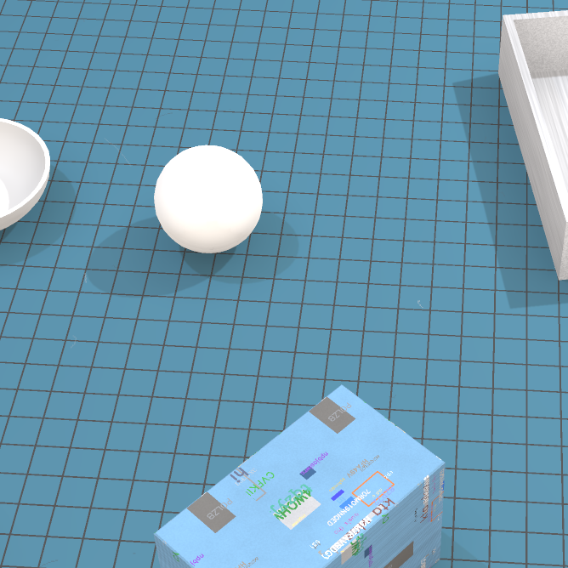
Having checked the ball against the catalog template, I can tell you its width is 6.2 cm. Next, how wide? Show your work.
Physical size = 6.2 cm (from the question)
There's nothing to calculate: the width is 6.2 cm.
